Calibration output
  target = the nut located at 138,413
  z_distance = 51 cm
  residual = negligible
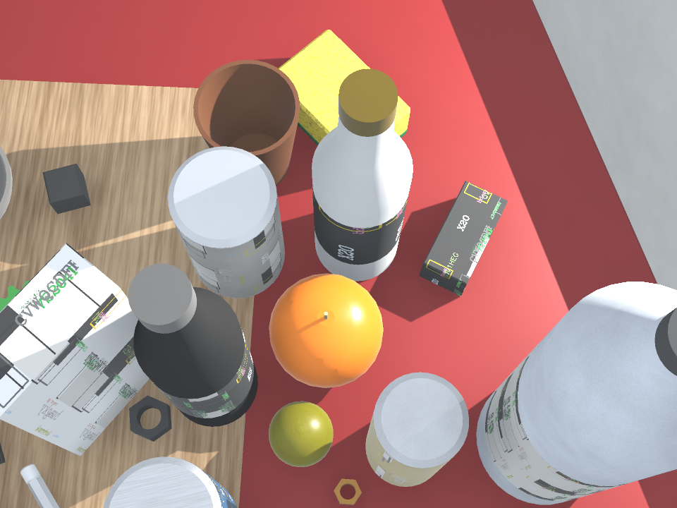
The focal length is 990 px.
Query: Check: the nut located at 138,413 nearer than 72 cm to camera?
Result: yes
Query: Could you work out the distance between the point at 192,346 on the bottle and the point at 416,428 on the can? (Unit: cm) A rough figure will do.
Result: 10
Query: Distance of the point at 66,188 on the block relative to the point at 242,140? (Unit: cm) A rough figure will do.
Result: 10
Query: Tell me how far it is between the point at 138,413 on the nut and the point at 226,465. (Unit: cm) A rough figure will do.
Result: 5
